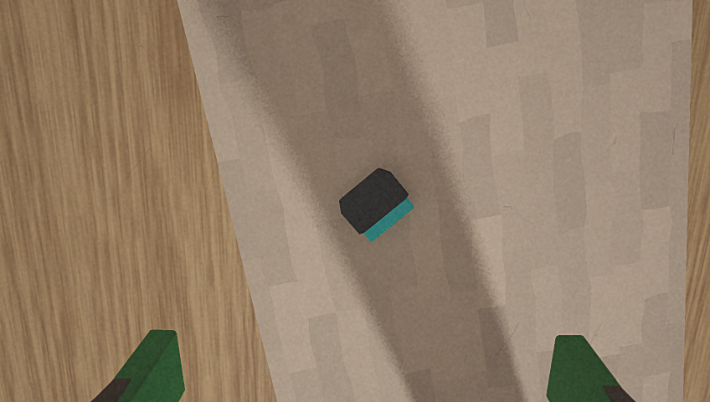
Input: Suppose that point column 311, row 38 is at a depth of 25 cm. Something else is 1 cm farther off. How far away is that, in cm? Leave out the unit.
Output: 26
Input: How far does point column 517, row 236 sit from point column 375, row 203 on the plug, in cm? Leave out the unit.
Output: 9.5
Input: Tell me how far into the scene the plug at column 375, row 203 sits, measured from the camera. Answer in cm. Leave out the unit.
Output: 26.7
